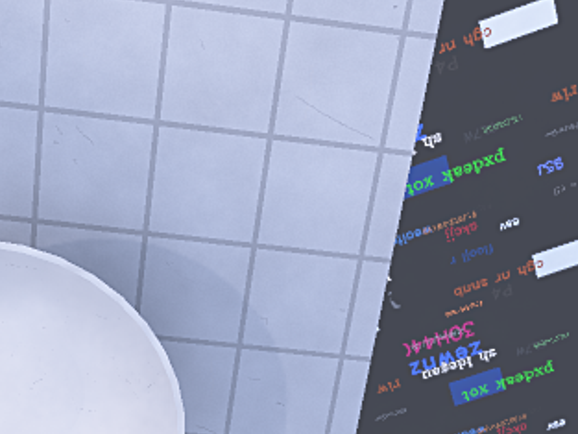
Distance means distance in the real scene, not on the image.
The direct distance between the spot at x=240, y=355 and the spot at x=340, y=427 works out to 6.5 cm.
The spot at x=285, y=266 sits 31.8 cm from the camera.
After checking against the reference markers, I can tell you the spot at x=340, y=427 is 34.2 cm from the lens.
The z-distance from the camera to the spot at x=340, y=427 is 34.2 cm.
